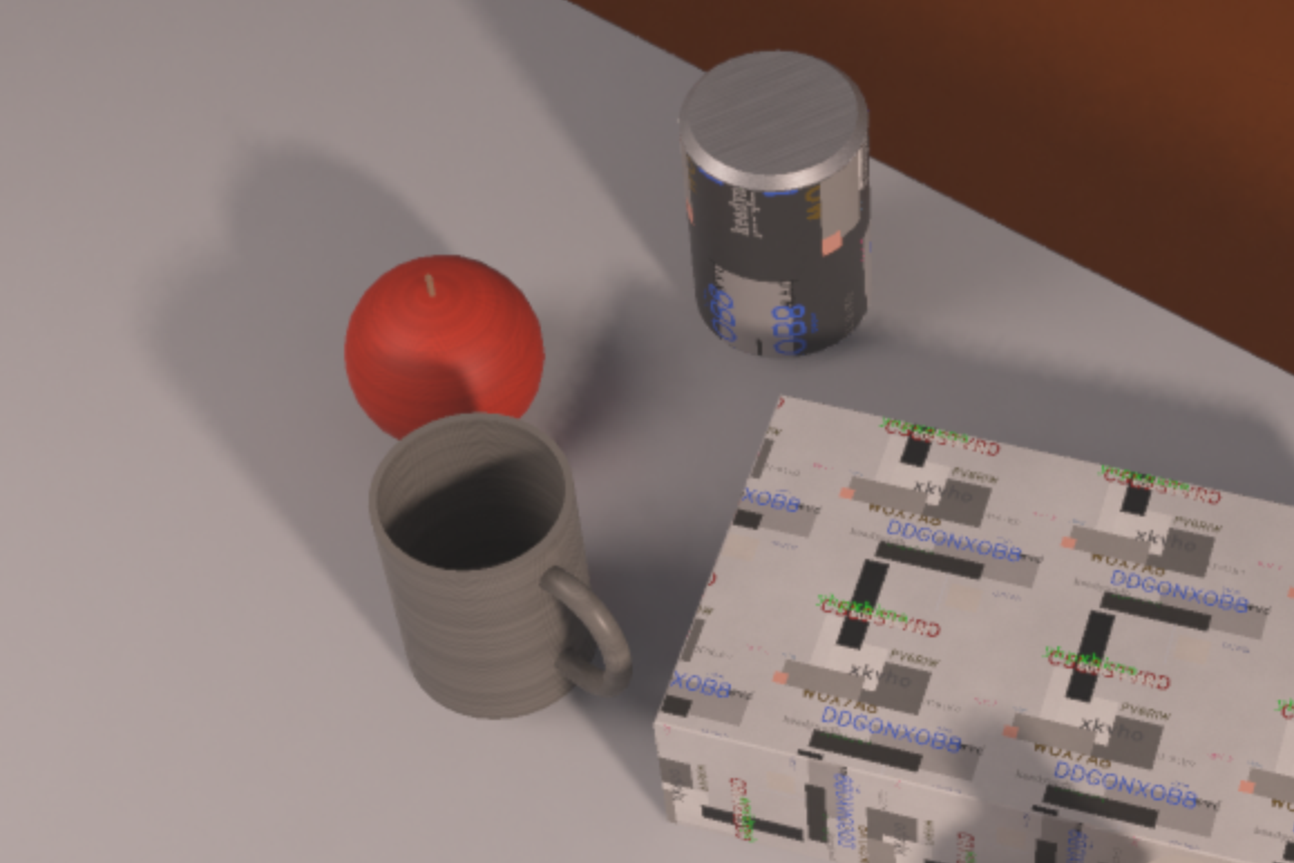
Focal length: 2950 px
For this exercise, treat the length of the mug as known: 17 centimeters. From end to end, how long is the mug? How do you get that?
Actual span: about 17.0 cm, as given
Answer: 17.0 cm
